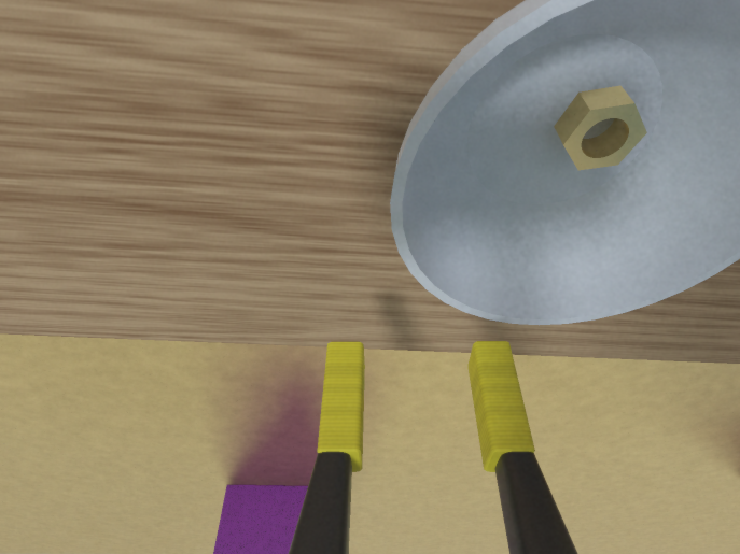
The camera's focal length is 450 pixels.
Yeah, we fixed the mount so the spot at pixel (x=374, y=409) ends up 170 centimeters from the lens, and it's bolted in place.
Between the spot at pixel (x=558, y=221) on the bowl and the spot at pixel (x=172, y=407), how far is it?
Around 179 centimeters.

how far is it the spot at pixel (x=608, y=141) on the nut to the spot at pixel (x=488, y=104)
Around 3.8 centimeters.

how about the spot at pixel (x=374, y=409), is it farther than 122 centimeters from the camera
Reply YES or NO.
YES.

